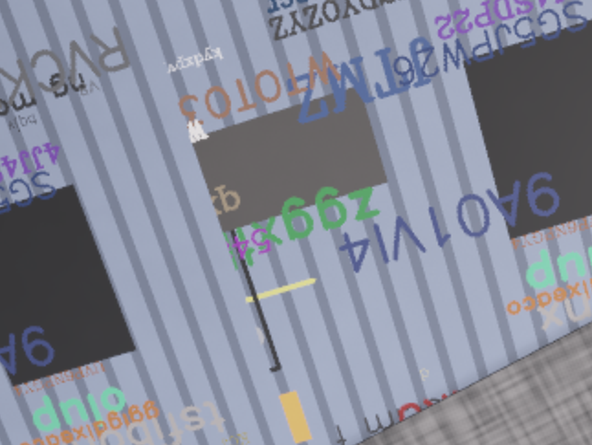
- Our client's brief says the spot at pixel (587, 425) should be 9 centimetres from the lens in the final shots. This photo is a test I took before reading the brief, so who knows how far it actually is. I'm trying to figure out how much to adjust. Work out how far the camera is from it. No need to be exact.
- 28 centimetres
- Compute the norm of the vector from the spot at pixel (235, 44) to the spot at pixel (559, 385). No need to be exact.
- 15 centimetres
